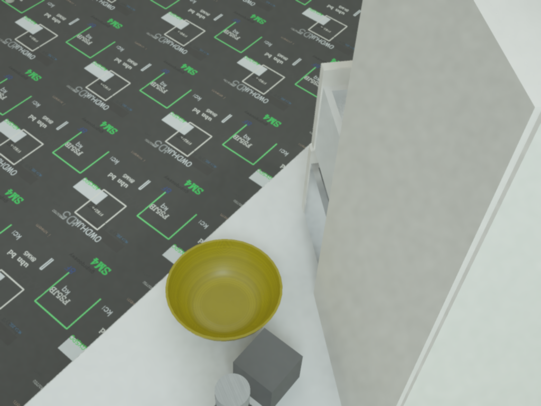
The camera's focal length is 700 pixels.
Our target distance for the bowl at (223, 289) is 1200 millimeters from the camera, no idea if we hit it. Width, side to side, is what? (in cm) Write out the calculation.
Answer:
Distance from the camera ≈ 87.6 cm
Opposite edges: (185, 328), (262, 251)
Size in the image = √((262 - 185)² + (328 - 251)²) = 109 px
Real size = distance from the camera · size in the image / focal length = 87.6 · 109 / 700 = 13.6 cm
